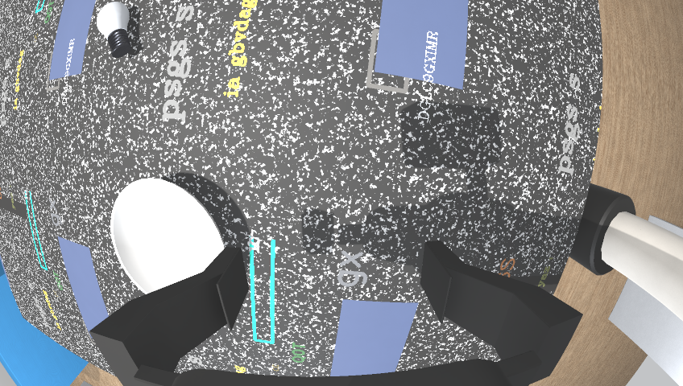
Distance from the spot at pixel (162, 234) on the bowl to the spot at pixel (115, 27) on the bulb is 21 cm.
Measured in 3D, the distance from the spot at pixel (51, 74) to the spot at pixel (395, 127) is 42 cm.
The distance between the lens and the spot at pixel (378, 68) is 21 cm.
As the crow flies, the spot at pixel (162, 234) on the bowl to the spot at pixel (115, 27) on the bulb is 21 cm.
